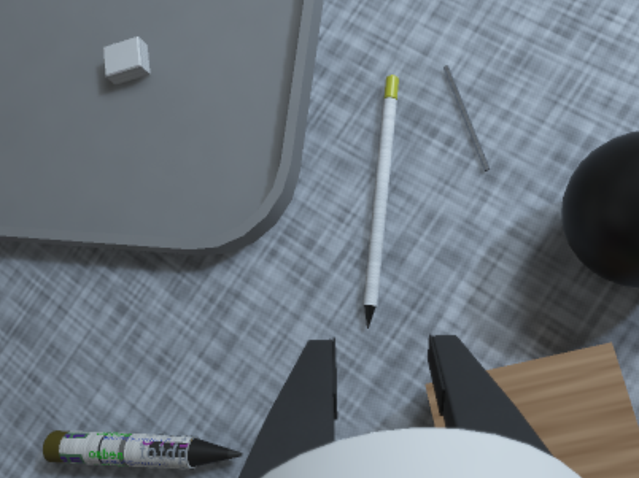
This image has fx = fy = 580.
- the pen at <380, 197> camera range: 30.4 centimetres
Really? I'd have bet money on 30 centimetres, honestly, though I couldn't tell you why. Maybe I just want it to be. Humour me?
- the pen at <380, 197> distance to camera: 30.4 centimetres
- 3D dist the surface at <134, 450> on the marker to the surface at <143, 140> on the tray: 17.8 centimetres
